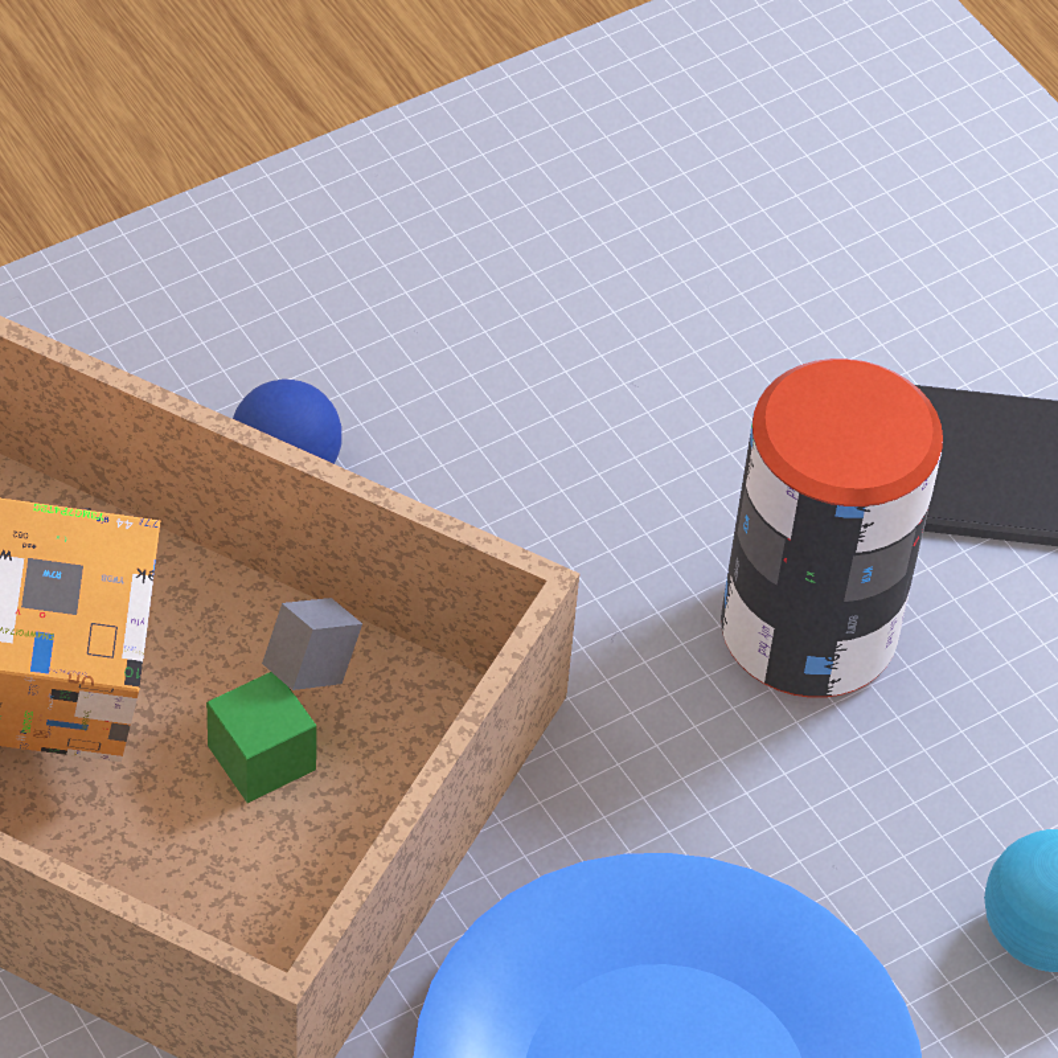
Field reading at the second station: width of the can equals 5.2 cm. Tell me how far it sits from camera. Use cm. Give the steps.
Actual span ~ 5.2 cm (from the question)
Opposite edges: (738, 513), (919, 543)
Span in pixels = sqrt((919 - 738)**2 + (543 - 513)**2) = 183 px
Focal length ~ 3550 px
Distance = focal length * actual span / span in pixels = 3550 * 5.2 / 183 = 100.9 cm
